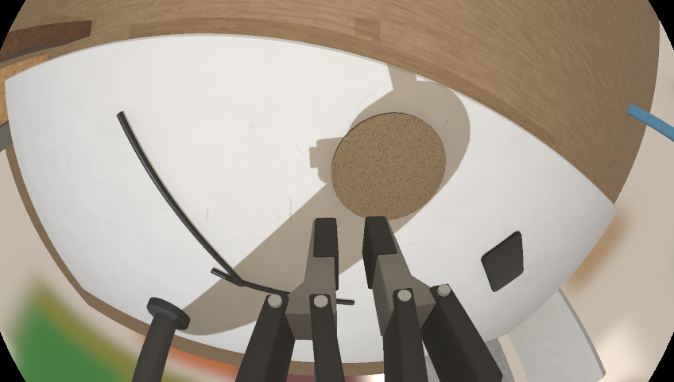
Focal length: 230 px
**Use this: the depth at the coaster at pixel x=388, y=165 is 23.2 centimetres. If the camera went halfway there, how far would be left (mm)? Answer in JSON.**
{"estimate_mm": 116}

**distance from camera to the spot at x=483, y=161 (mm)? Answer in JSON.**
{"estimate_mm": 240}

